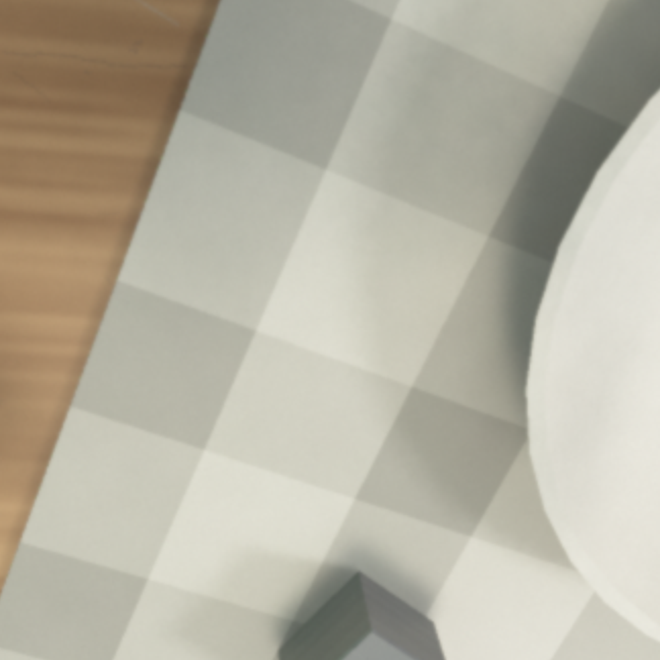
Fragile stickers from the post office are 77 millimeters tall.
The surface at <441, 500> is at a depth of 200 millimeters.
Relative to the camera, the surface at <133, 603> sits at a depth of 202 millimeters.
